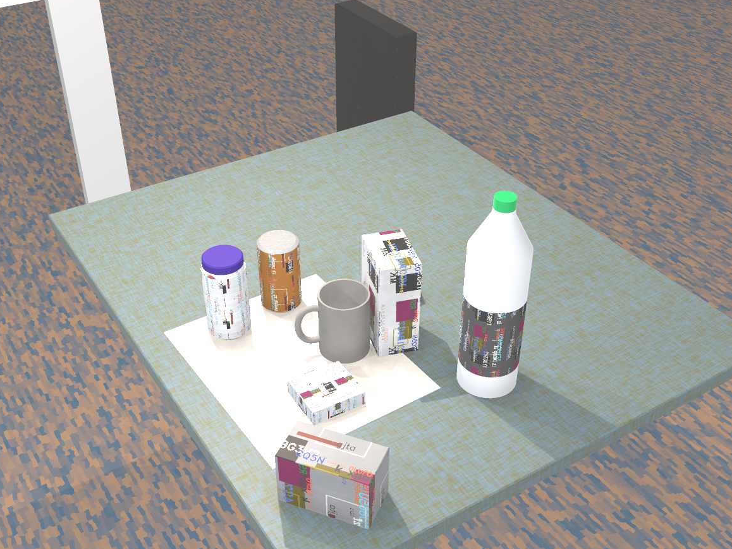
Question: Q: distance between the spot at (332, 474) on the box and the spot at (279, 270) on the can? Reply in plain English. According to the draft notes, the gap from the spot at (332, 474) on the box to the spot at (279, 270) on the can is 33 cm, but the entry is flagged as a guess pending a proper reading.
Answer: That's roughly 42.2 cm.

